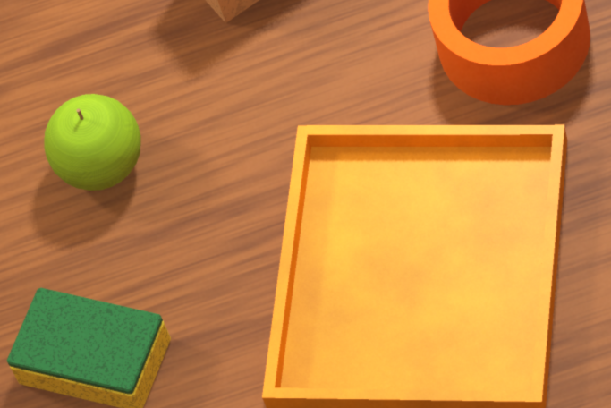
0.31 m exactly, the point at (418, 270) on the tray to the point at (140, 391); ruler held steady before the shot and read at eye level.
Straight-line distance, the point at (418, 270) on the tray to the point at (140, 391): 0.31 m.
